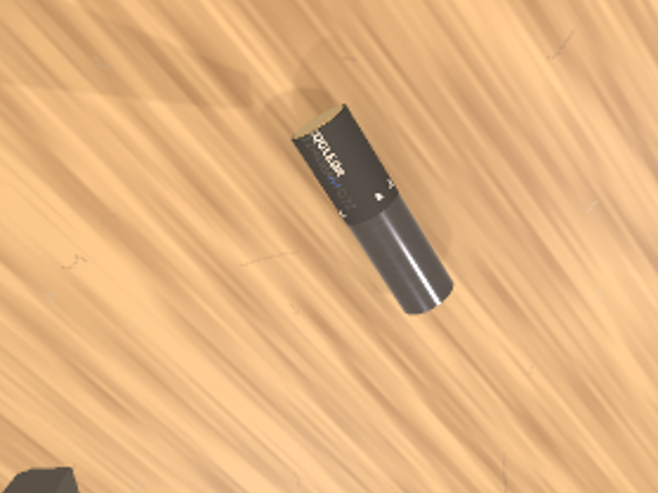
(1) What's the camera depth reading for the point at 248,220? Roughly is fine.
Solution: Approximately 8 in.
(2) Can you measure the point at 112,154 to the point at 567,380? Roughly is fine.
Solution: approx 7 in
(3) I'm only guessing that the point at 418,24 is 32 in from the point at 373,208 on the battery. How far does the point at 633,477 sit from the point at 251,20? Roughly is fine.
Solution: Estimated: 9 in.
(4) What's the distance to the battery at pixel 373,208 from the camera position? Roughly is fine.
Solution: It's about 7 in away.
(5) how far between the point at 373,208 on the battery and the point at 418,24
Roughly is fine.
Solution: They're about 2 in apart.
